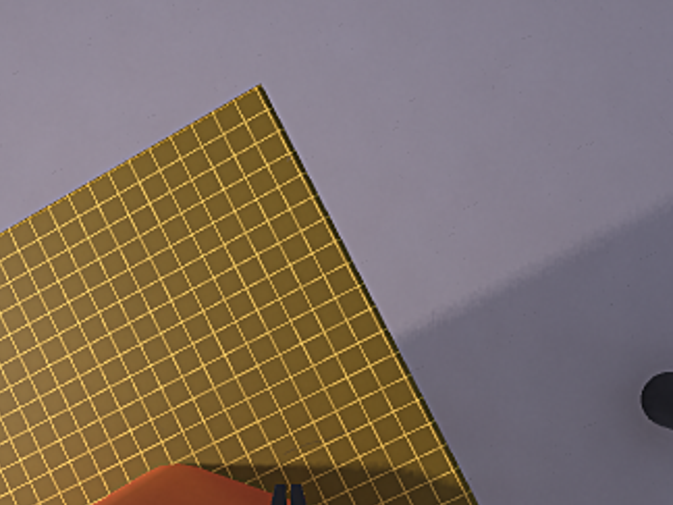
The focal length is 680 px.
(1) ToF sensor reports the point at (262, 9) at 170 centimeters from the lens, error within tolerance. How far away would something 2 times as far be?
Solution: 340 centimeters
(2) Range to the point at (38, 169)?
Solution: ~168 centimeters
